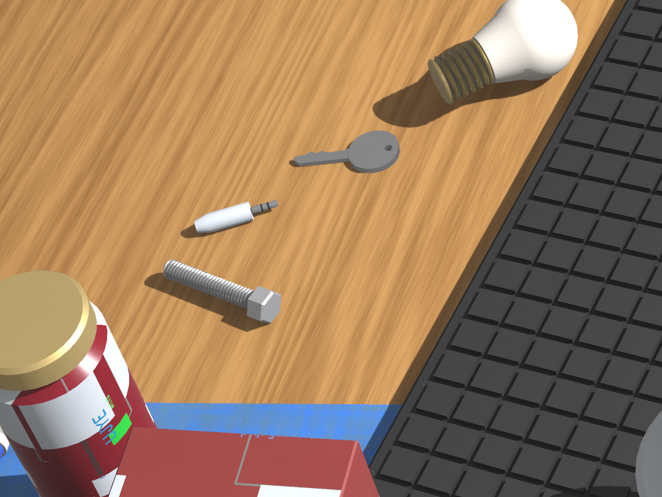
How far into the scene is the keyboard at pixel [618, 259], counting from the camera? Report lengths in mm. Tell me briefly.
Close to 1160 millimetres.
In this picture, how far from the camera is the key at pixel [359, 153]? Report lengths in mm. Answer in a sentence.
It's about 1261 millimetres away.
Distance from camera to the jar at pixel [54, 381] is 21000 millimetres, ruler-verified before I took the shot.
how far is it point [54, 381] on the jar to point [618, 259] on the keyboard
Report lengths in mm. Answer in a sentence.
The distance is about 286 millimetres.
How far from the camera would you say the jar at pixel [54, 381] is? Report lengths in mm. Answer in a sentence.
21000 millimetres can't be right. It looks like about 1031 millimetres.
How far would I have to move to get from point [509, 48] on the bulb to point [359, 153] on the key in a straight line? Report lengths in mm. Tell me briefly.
About 93 millimetres apart.
